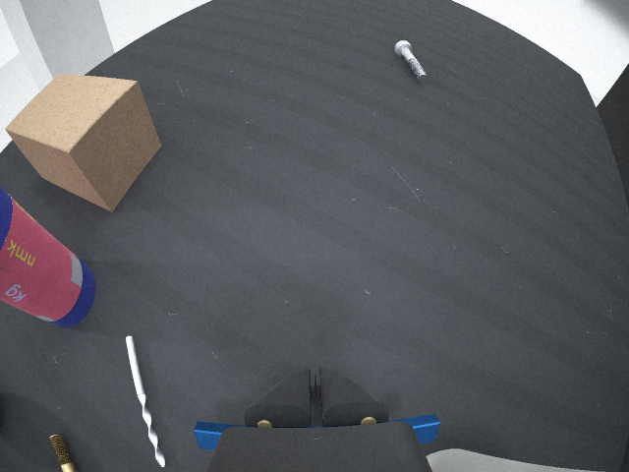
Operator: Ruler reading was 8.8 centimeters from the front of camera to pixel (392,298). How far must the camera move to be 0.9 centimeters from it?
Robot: 7.9 centimeters
